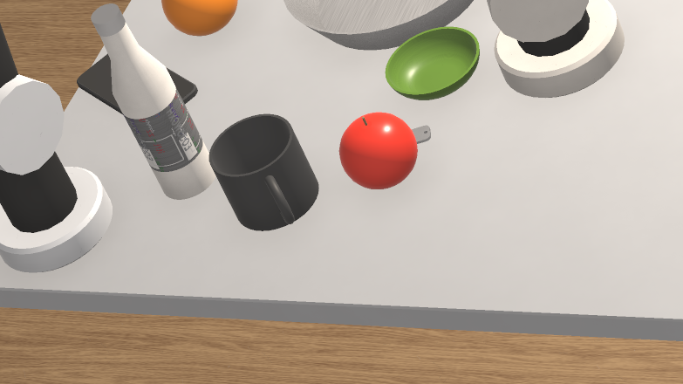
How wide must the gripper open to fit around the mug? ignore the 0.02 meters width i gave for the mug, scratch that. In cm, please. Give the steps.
Depth ≈ 326.6 cm
Edge pixels: (225, 192), (304, 153)
Apparent size = sqrt((304 - 225)^2 + (192 - 153)^2) = 88 px
Focal length ≈ 3290 px
True size = depth * apparent size / focal length = 326.6 * 88 / 3290 = 8.7 cm
